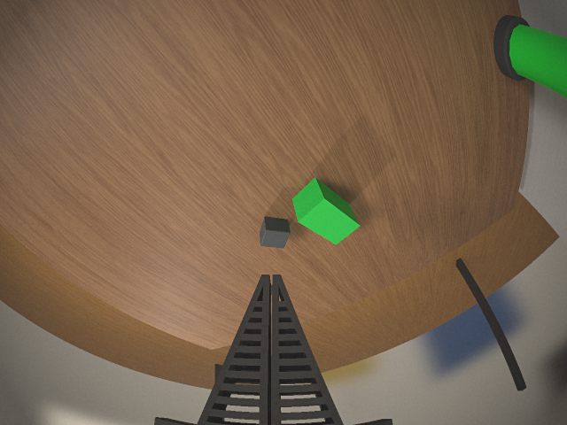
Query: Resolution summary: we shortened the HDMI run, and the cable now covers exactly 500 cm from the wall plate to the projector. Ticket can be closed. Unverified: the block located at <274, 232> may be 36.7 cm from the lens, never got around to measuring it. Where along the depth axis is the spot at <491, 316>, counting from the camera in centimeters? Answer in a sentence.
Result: Seen from the camera, the spot at <491, 316> lies at a depth of 127.9 cm.
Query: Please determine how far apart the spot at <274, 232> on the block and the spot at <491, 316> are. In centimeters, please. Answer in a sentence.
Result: A straight line from the spot at <274, 232> on the block to the spot at <491, 316> would be 211.1 cm long.
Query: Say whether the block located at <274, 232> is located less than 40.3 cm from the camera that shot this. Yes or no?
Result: yes
